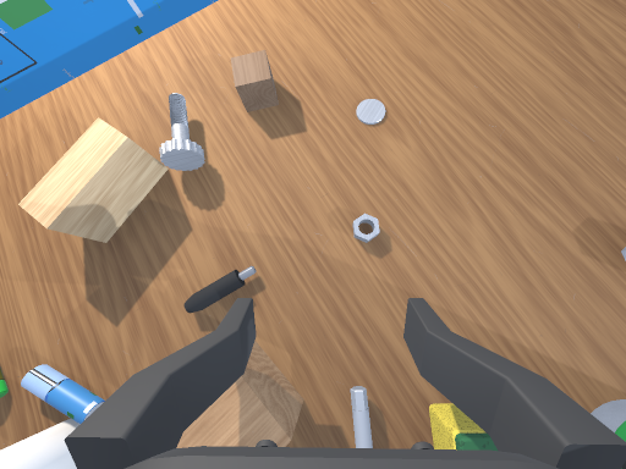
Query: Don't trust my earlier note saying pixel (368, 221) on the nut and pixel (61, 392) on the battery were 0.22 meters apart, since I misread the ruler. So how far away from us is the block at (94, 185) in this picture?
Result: 0.162 meters.
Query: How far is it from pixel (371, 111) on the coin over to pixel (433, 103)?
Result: 0.048 meters.
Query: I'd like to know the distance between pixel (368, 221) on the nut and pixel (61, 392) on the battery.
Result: 0.217 meters.
